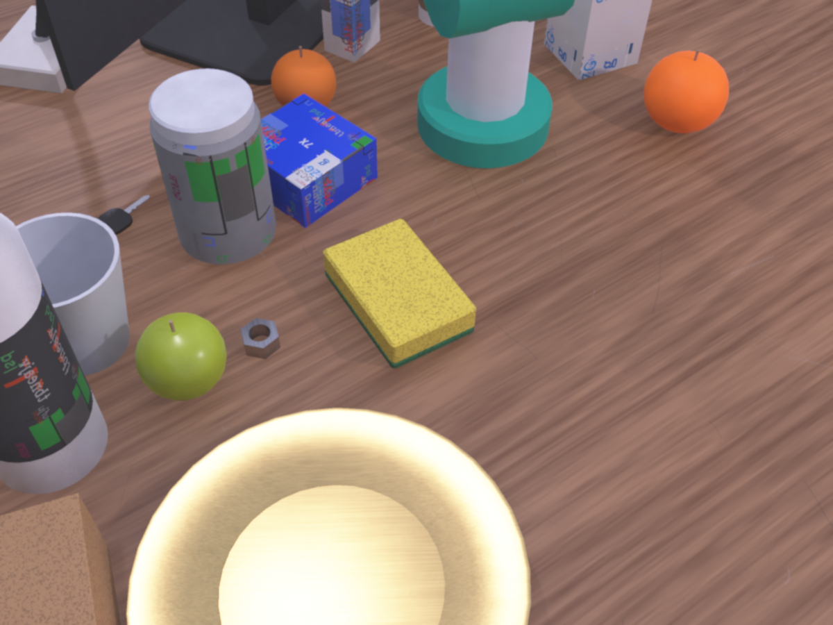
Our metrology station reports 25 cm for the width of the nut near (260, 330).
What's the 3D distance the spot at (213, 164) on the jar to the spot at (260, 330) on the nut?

~126 mm

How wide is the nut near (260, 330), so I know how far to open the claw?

25 cm can't be right. It looks like about 25 mm.

